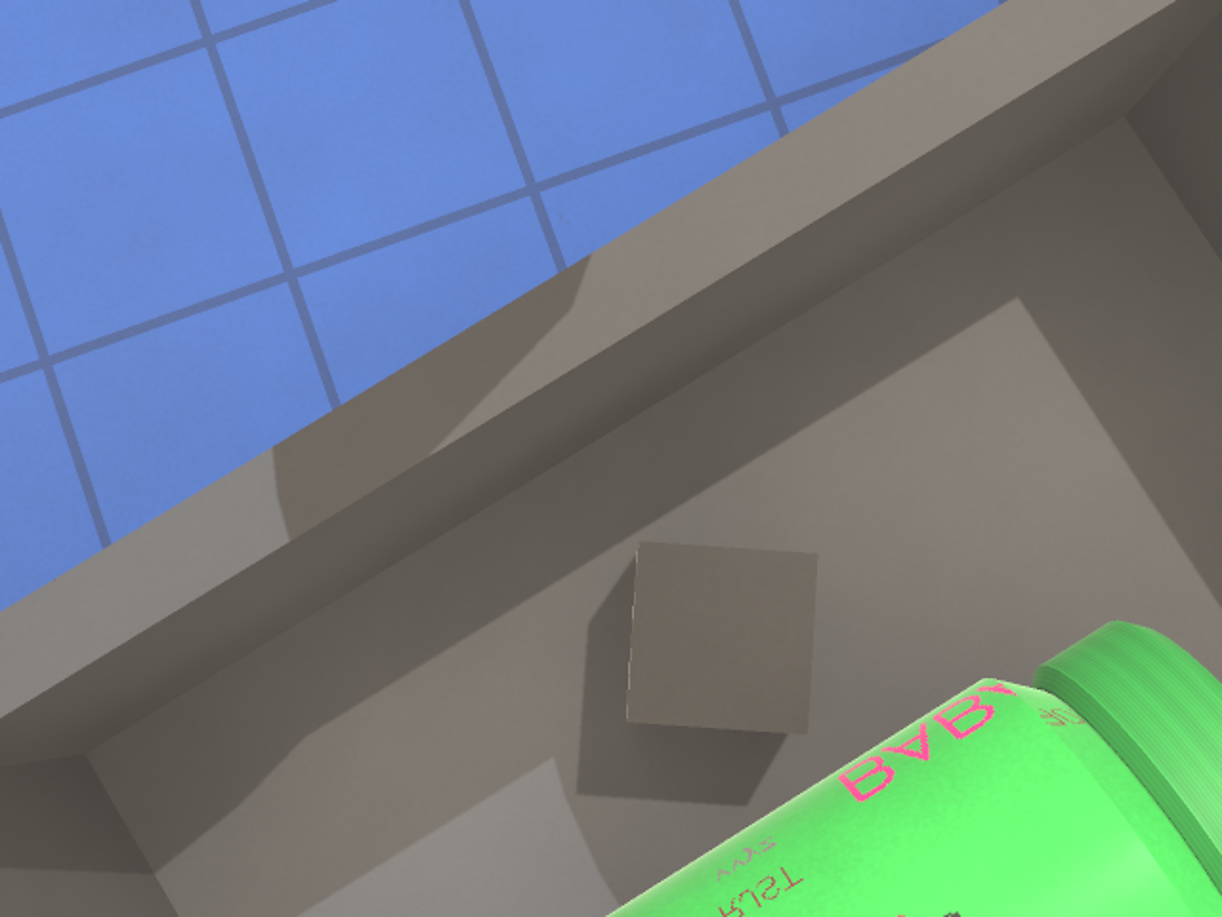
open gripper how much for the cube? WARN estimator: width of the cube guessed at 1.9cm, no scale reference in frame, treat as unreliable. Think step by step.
Distance ≈ 24.8 cm
Edges: (633, 631), (812, 644)
Span in the image = √((812 − 633)² + (644 − 631)²) = 179 px
Focal length ≈ 1870 px
Actual span = distance × span in the image ÷ focal length = 24.8 × 179 ÷ 1870 = 2.4 cm
